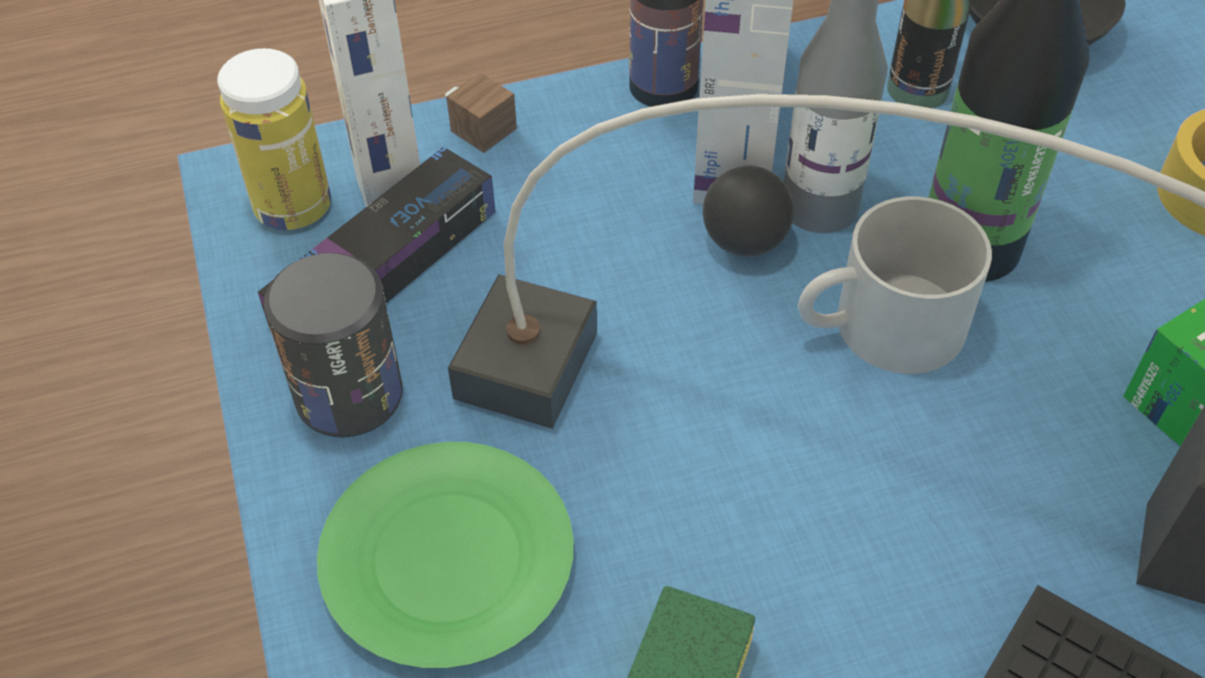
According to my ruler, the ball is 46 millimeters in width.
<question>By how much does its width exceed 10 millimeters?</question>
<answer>36 millimeters</answer>
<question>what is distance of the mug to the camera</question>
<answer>around 704 millimeters</answer>
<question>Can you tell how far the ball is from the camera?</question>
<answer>around 688 millimeters</answer>
